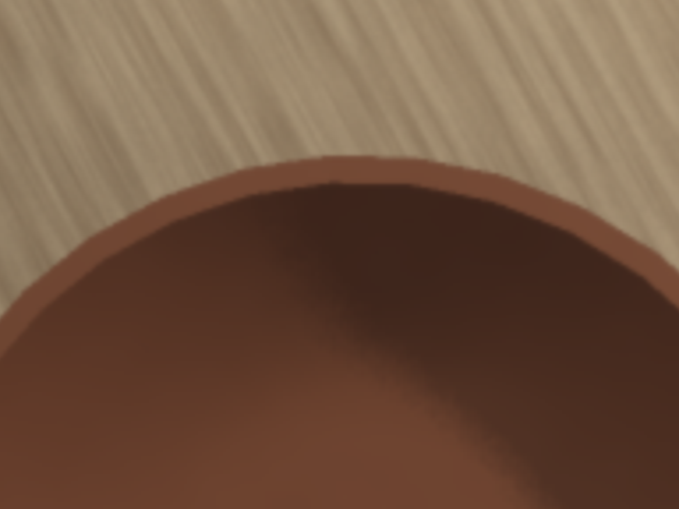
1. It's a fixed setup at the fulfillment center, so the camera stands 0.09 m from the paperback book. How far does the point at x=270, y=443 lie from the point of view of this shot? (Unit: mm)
About 197 mm from the camera.
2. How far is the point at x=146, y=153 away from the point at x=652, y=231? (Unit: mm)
I get 64 mm.
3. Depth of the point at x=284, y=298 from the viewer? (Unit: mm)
About 192 mm.
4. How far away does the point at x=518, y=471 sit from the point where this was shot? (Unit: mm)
192 mm from the camera.
